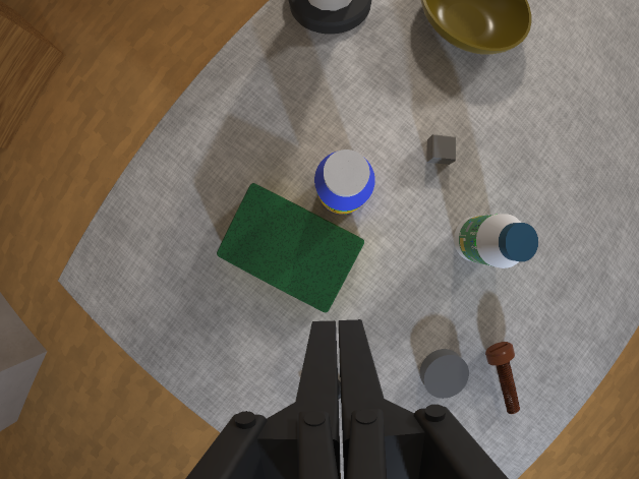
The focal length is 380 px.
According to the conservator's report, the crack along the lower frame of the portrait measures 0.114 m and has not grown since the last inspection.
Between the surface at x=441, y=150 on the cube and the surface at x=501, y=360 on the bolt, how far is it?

0.215 m.

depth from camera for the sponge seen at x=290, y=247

0.332 m.

